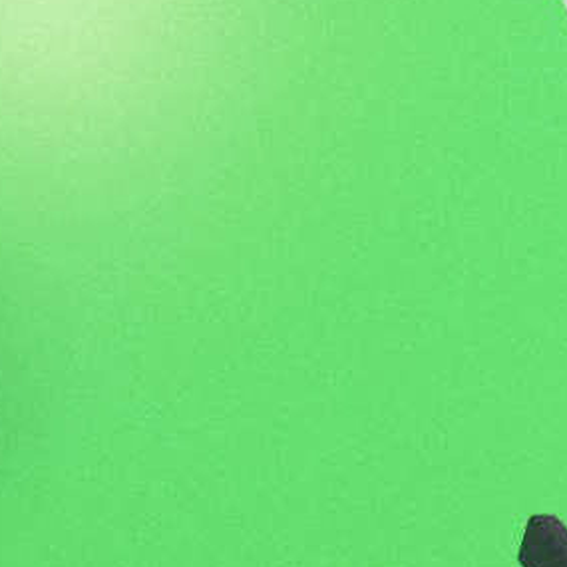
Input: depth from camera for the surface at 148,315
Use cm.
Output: 30.6 cm
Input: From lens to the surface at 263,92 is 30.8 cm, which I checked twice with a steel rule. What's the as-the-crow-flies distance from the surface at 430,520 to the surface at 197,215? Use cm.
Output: 26.5 cm
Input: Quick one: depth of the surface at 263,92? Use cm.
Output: 30.8 cm
